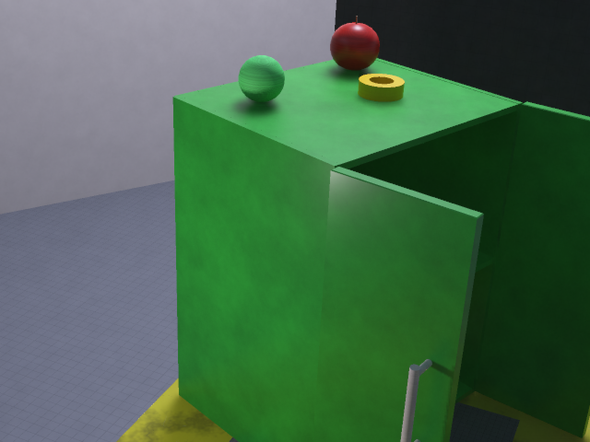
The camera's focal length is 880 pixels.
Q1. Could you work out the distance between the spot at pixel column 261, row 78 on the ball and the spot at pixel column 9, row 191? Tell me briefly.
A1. About 277.6 centimeters apart.

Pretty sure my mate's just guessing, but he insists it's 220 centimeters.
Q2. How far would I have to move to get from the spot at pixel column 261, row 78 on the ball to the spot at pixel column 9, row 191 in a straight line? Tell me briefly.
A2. Looks like 277.6 centimeters.

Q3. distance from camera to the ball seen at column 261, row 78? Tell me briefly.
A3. I'd estimate 104.7 centimeters.

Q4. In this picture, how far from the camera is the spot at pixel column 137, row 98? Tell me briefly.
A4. It's 372.6 centimeters away.

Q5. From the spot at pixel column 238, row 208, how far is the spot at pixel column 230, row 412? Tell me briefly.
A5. I get 31.1 centimeters.

